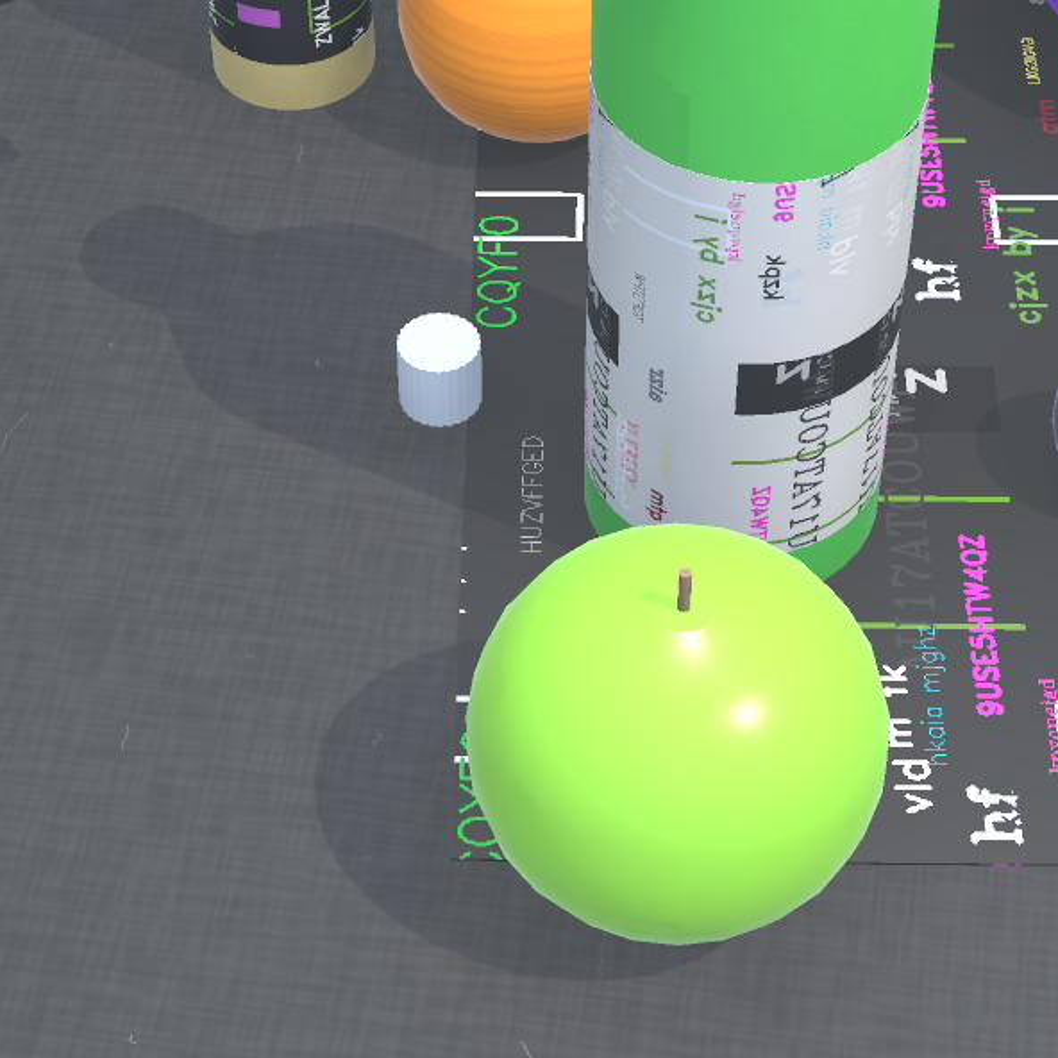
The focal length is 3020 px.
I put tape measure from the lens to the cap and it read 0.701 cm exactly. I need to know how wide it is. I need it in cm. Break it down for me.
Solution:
0.701 cm can't be right, so I'll go by the picture.
Depth: about 70.1 cm
Endpoints: (399, 371), (480, 368)
Size in the image = sqrt((480 - 399)^2 + (371 - 368)^2) = 81 px
Real size = depth * size in the image / focal length = 70.1 * 81 / 3020 = 1.9 cm
